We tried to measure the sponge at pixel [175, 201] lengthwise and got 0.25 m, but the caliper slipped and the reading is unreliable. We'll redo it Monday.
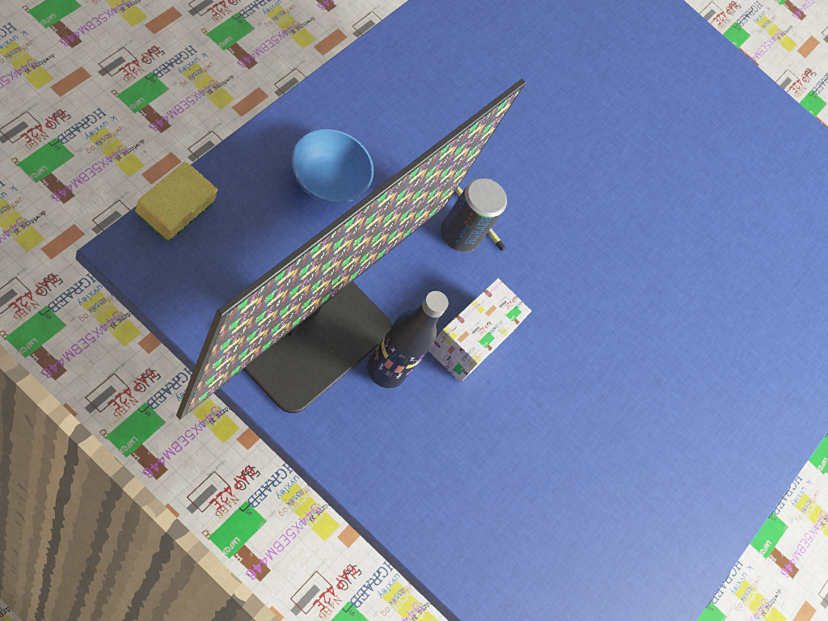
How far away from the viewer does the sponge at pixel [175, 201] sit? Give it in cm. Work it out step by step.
Actual size ≈ 10.6 cm
Endpoints: (148, 225), (203, 177)
Size in pixels = √((203 − 148)² + (225 − 177)²) = 73 px
Focal length ≈ 1240 px
Depth = focal length × actual size ÷ size in pixels = 1240 × 10.6 ÷ 73 = 180.1 cm
